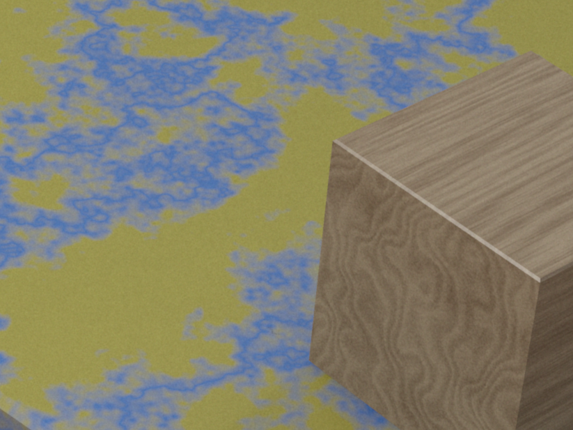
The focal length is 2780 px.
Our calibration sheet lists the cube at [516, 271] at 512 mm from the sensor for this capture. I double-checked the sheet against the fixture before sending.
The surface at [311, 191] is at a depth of 621 mm.
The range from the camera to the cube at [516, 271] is 512 mm.
